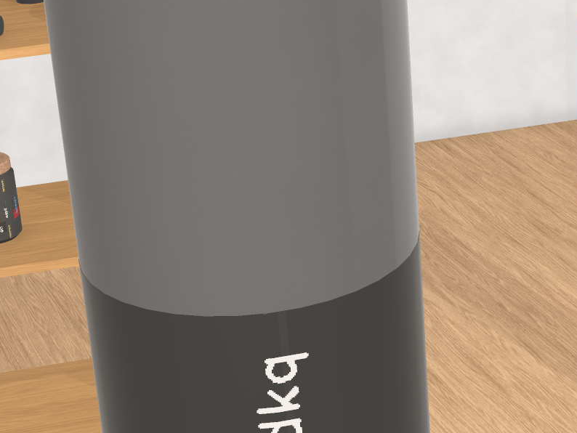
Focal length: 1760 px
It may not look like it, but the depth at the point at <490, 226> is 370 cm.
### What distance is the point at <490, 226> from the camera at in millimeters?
3700 millimetres

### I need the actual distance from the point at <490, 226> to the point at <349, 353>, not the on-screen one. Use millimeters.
3199 millimetres

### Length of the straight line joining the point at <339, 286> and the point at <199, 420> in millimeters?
59 millimetres

